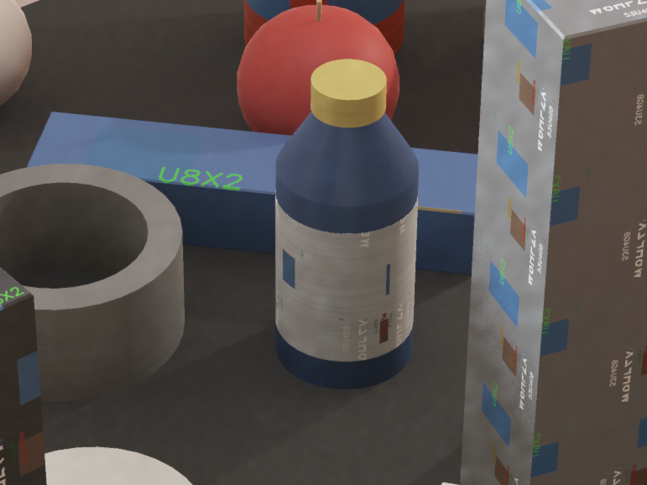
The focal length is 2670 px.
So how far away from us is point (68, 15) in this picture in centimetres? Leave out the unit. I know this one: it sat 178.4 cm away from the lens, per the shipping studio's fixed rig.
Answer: 178.4
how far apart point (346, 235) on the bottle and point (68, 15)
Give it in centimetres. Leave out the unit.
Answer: 44.4
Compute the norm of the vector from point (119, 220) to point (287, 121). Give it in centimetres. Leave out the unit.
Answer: 13.5
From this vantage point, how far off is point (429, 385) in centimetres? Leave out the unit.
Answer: 147.3
